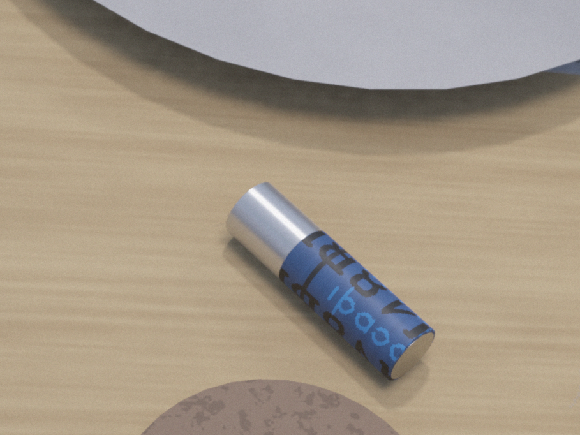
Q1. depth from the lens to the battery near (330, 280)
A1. Seen from the camera, the battery near (330, 280) lies at a depth of 502 mm.

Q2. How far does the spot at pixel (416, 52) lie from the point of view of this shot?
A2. The spot at pixel (416, 52) sits 561 mm from the camera.

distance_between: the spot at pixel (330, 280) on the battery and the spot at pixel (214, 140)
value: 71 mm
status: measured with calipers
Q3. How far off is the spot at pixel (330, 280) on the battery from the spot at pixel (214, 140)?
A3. In the real scene, the spot at pixel (330, 280) on the battery and the spot at pixel (214, 140) are separated by 71 mm, point to point.

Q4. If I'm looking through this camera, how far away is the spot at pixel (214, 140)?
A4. The z-distance from the camera to the spot at pixel (214, 140) is 553 mm.

